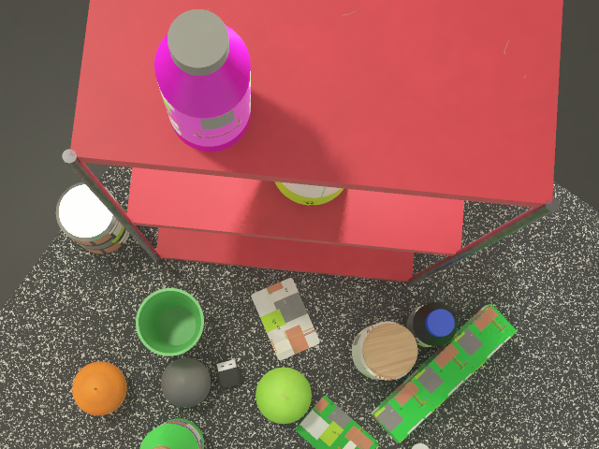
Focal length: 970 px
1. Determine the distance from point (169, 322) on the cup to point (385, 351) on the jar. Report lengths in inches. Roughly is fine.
10 in
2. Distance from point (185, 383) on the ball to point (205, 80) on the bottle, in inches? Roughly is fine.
25 in
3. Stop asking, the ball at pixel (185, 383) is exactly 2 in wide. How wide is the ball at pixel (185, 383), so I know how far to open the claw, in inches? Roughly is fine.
2 in
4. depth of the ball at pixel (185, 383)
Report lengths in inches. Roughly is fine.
40 in
